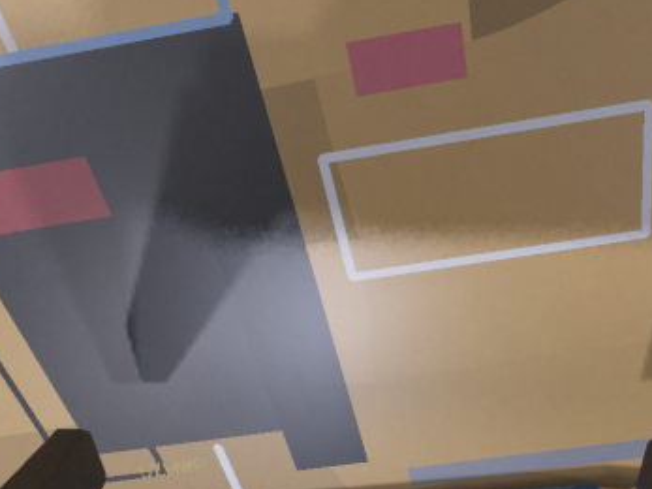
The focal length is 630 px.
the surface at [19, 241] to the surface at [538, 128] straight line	8.9 cm
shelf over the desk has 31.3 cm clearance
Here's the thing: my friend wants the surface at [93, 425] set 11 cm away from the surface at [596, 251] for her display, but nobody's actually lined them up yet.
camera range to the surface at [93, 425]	13.4 cm
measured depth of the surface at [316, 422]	12.7 cm
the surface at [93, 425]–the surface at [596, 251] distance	10.6 cm
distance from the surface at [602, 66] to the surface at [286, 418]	8.7 cm
